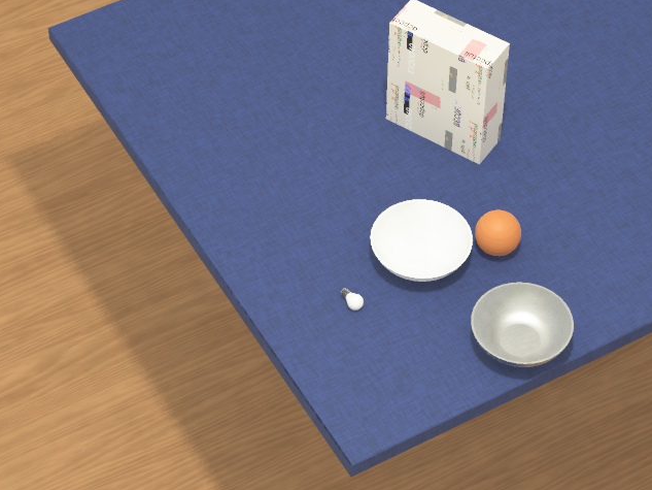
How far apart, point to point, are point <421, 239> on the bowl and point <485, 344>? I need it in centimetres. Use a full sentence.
Taking depth into account, point <421, 239> on the bowl and point <485, 344> are 22 cm apart.
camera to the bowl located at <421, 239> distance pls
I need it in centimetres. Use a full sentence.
The distance from the camera to the bowl located at <421, 239> is 325 cm.
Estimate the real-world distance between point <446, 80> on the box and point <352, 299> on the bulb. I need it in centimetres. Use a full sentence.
The vector from point <446, 80> on the box to point <352, 299> on the bulb has a length of 36 cm.
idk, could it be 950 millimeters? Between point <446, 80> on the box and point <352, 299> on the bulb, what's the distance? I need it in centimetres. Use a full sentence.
The vector from point <446, 80> on the box to point <352, 299> on the bulb has a length of 36 cm.
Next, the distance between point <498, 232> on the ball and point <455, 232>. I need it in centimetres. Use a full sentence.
In the real scene, point <498, 232> on the ball and point <455, 232> are separated by 8 cm, point to point.
